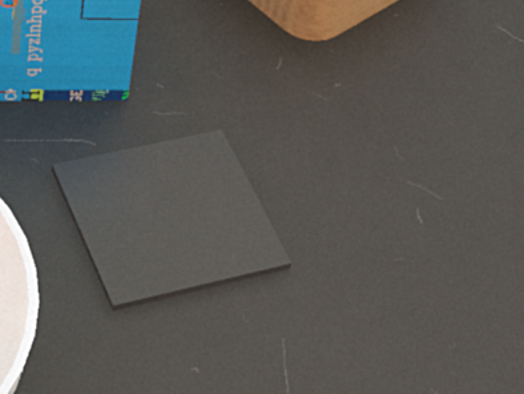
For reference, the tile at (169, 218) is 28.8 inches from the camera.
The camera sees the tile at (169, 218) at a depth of 28.8 inches.
